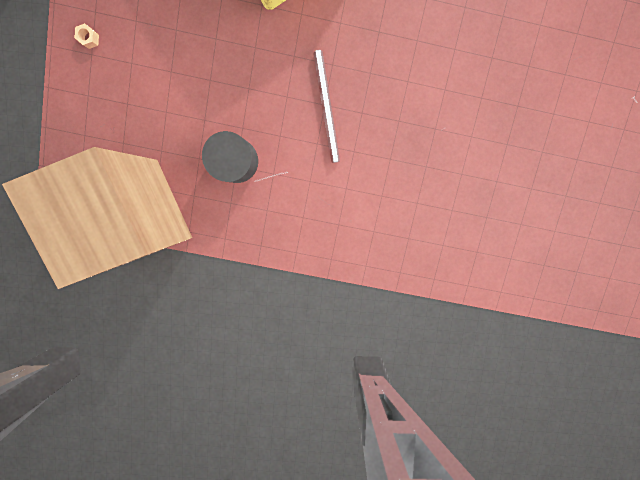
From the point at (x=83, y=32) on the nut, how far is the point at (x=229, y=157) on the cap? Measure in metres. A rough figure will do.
Roughly 0.11 m.
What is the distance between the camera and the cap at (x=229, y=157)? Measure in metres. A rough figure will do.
Somewhere near 0.17 m.
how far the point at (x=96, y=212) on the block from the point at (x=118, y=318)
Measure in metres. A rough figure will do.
Estimated: 0.1 m.
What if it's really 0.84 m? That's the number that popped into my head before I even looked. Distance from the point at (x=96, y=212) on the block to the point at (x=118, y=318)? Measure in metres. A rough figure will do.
It comes to 0.1 m.
